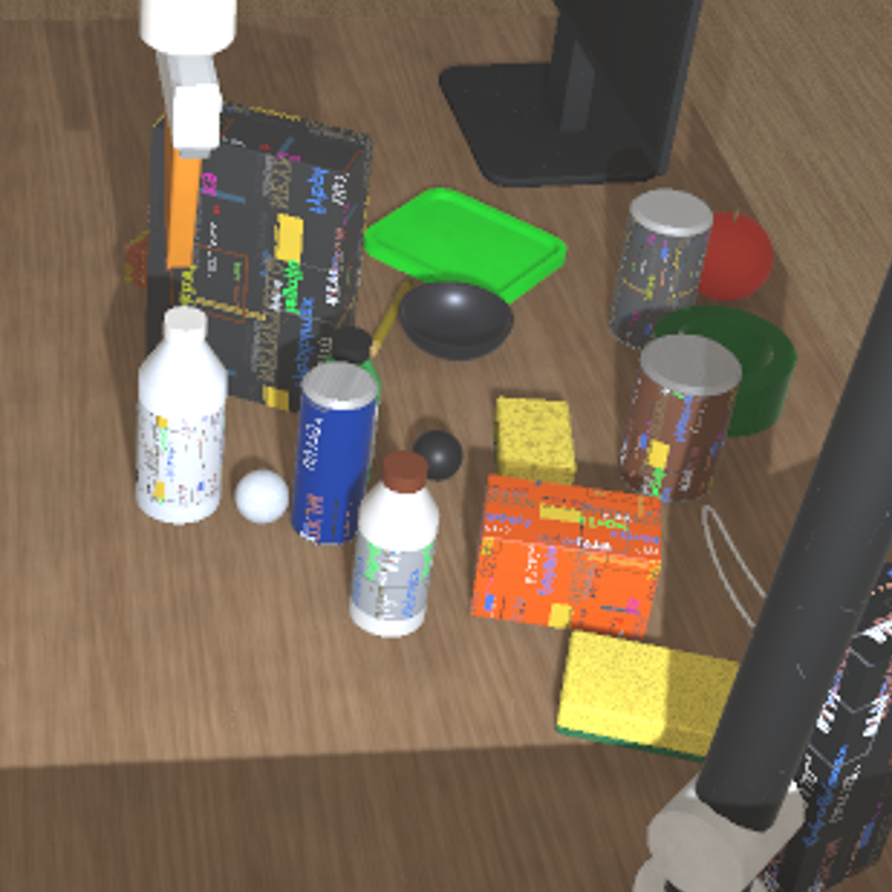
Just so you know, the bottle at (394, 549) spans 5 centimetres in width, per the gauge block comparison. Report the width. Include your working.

Physical size ≈ 5.0 cm (your figure)
Answer: 5.0 cm
